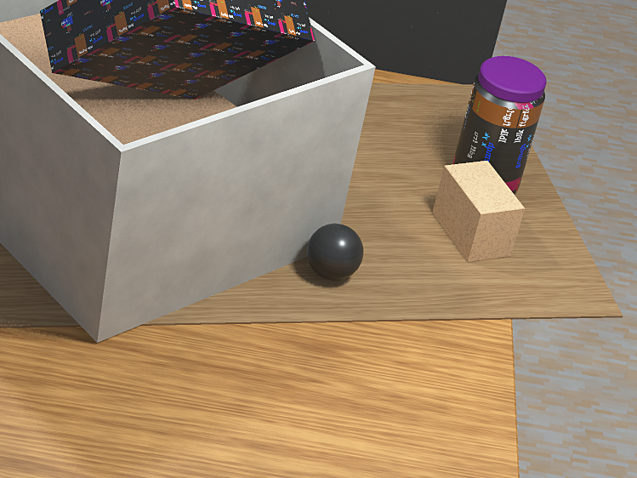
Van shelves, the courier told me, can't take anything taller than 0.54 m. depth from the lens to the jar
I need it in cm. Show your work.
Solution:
True size ≈ 11.5 cm
Opposite edges: (488, 161), (518, 58)
Size in the image = √((518 − 488)² + (161 − 58)²) = 107 px
Focal length ≈ 1730 px
Distance = focal length × true size ÷ size in the image = 1730 × 11.5 ÷ 107 = 185.9 cm
